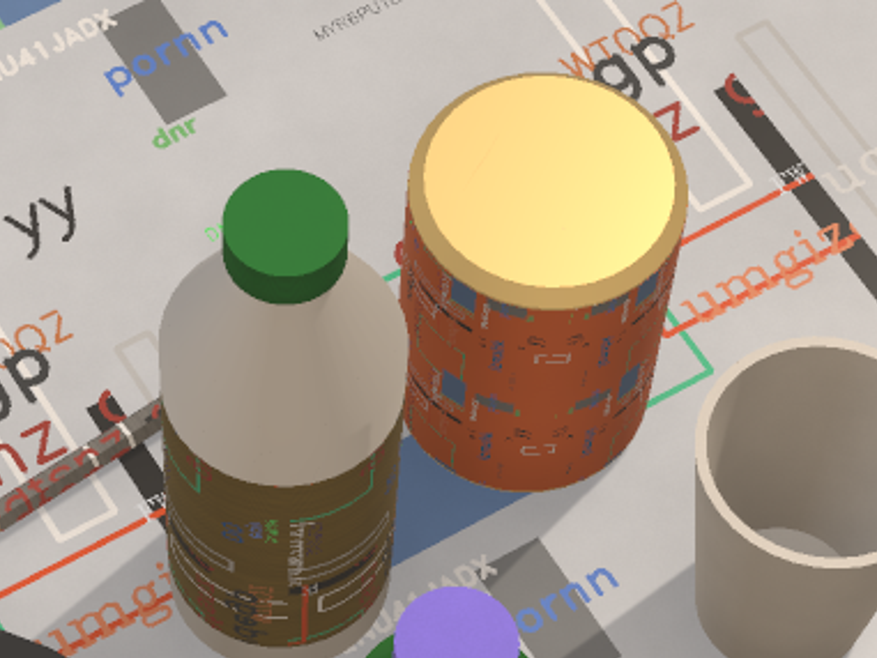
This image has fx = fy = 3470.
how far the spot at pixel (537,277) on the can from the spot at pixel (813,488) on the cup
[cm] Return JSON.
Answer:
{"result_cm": 12}
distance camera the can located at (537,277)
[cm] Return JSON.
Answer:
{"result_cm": 89.8}
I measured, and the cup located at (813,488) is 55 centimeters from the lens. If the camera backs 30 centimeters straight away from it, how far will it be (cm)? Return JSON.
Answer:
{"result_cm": 85}
